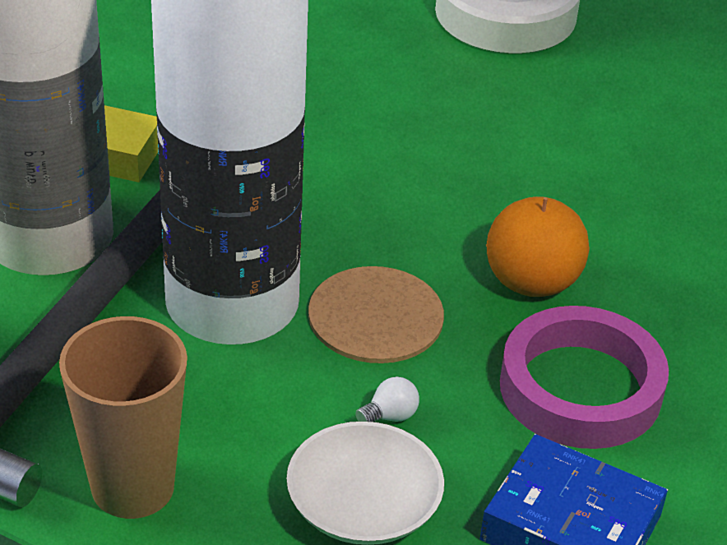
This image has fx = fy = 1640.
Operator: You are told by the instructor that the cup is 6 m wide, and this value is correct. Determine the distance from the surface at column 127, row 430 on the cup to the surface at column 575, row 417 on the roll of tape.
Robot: Approximately 27.5 centimetres.
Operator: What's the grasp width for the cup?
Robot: About 6 centimetres, going by the photo. Is 6 m a typo?
